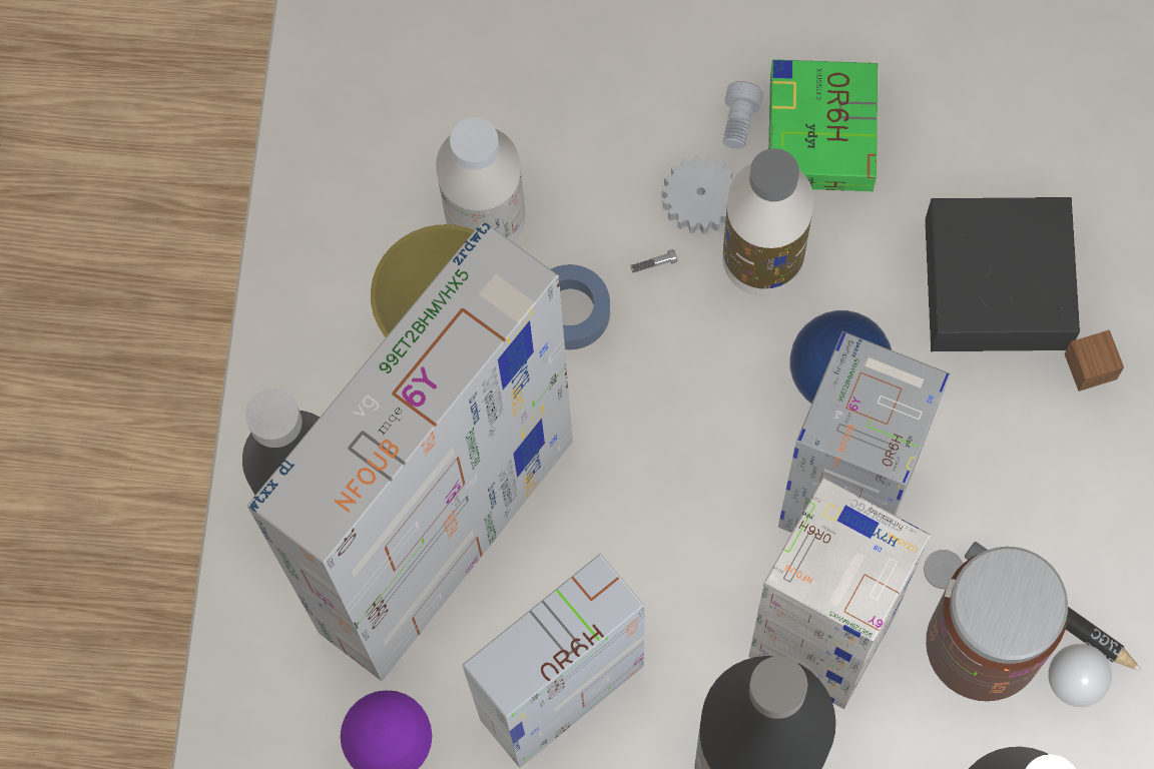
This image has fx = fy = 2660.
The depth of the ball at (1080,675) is 1.65 m.
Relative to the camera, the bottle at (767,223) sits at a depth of 1.65 m.
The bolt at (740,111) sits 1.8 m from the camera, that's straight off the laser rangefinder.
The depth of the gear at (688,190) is 1.79 m.
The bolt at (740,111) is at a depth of 1.8 m.
